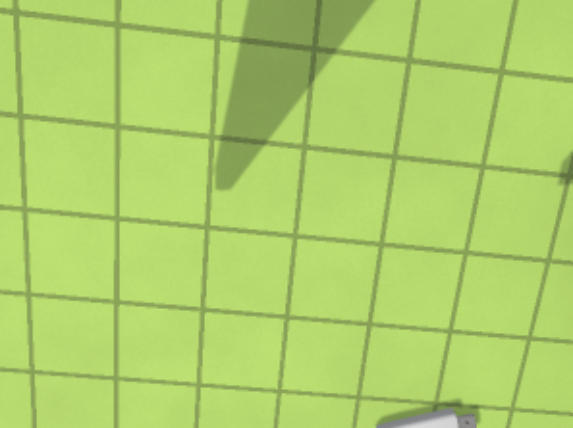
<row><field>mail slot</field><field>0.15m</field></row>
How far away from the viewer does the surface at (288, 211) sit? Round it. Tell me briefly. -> About 0.18m.
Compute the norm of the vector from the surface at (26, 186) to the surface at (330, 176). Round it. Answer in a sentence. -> They're about 0.1m apart.
